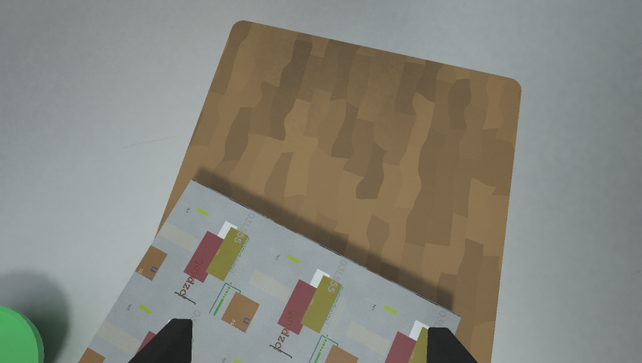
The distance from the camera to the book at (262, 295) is 220 millimeters.
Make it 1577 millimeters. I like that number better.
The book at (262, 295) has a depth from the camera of 220 millimeters.
